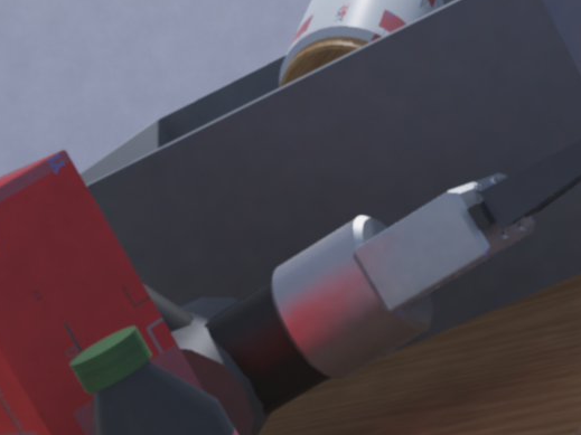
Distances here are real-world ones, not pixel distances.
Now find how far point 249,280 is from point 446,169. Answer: 14.5 cm or so.
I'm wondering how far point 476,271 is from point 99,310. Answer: Roughly 32.3 cm.
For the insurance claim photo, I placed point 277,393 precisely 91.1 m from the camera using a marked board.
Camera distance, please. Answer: 91.1 m can't be right. It looks like about 91.1 cm.
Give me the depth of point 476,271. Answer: 103.4 cm.
